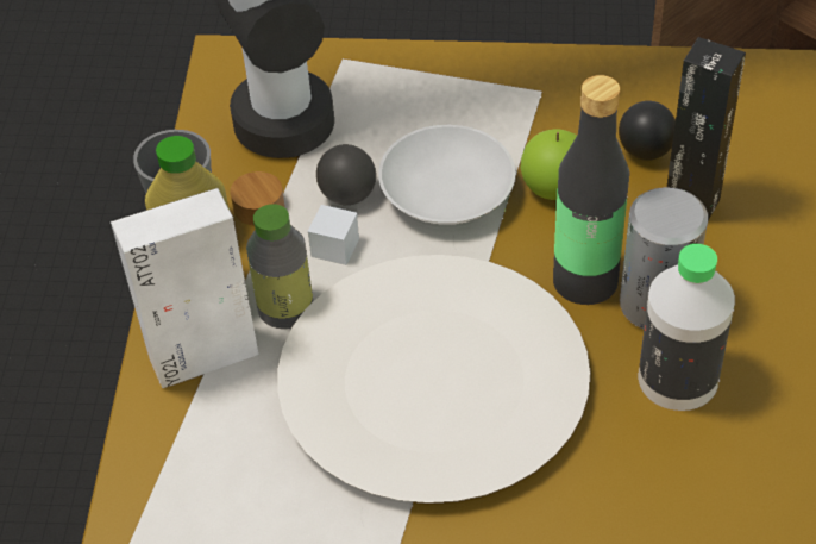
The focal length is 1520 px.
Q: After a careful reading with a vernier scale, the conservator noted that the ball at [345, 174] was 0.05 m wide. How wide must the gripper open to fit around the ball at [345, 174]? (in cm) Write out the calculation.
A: Actual span = 5.0 cm (your figure)
There's nothing to calculate: the width is 5.0 cm.
